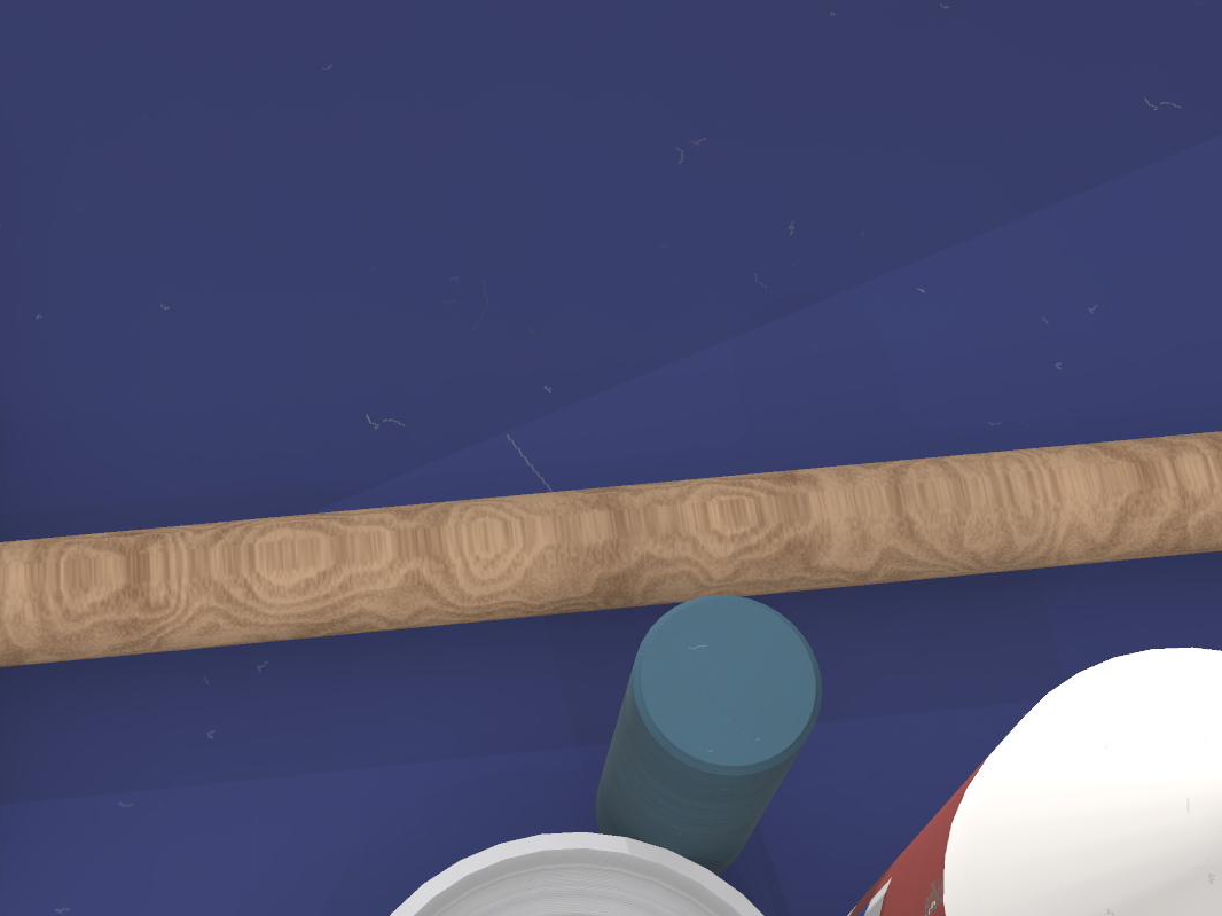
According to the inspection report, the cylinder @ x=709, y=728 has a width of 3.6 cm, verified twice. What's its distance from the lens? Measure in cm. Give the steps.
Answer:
True span = 3.6 cm (your figure)
Edges: (623, 698), (794, 758)
Span in pixels = sqrt((794 - 623)^2 + (758 - 698)^2) = 181 px
Focal length ≈ 2000 px
Distance from the camera = focal length * true span / span in pixels = 2000 * 3.6 / 181 = 39.8 cm
